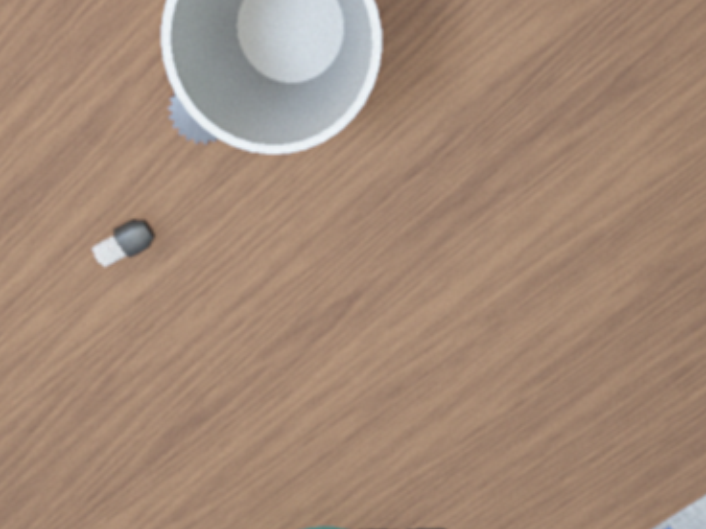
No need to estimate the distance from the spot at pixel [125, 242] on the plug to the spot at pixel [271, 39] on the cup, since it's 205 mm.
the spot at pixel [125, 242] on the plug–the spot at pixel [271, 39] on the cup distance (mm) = 205
